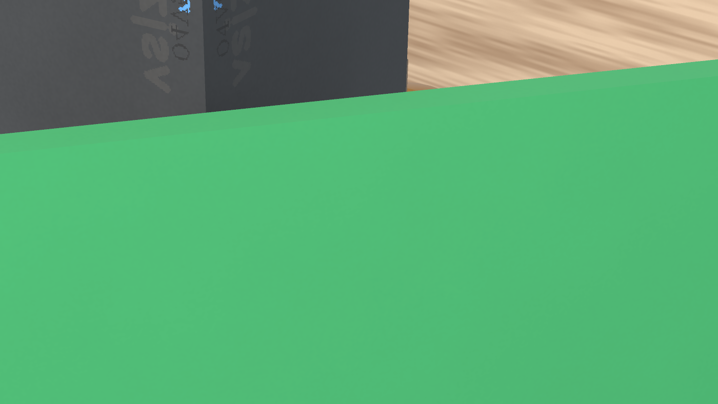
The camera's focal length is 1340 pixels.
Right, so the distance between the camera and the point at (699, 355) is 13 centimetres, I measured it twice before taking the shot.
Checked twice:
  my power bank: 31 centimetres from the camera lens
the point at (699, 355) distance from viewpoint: 13 centimetres
